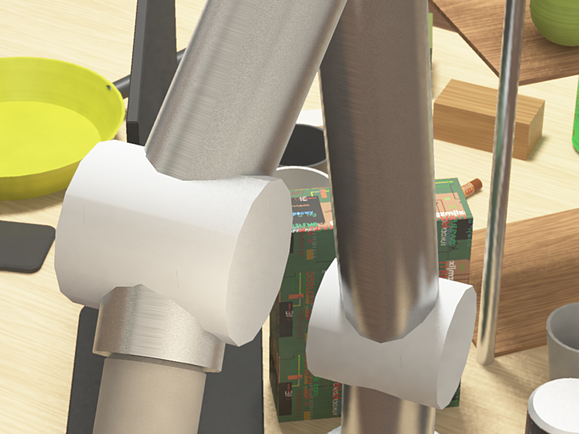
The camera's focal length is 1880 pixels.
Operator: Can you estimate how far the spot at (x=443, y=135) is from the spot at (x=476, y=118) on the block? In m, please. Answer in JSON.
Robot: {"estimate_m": 0.05}
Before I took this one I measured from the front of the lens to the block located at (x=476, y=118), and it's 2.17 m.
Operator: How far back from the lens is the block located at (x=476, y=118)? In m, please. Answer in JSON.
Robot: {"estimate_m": 2.17}
